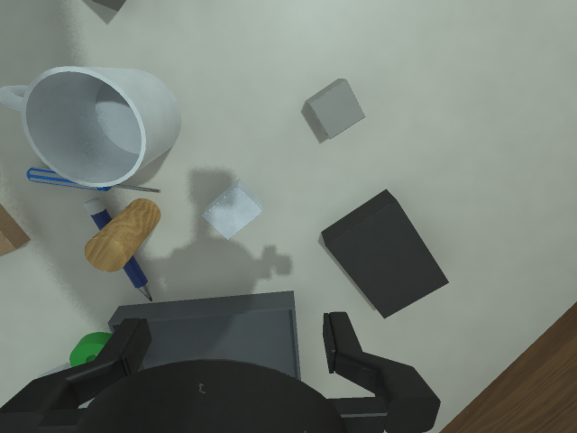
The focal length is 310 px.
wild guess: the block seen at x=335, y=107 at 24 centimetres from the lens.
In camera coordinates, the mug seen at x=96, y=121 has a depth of 29.7 centimetres.
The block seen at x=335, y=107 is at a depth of 27.3 centimetres.
